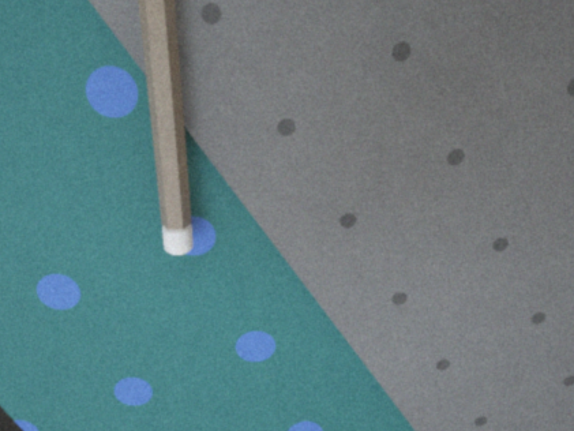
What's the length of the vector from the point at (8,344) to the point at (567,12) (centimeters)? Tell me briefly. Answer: 20.2 cm
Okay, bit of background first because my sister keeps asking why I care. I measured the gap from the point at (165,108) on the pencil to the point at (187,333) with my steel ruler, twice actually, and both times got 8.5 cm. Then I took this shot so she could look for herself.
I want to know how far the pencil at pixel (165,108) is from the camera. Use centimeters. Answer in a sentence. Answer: That's 13 cm.
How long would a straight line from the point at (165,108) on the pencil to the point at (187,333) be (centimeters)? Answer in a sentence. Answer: That's given as 8.5 cm.
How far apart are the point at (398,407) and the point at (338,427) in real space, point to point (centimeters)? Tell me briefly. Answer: Straight line: 2.6 cm.
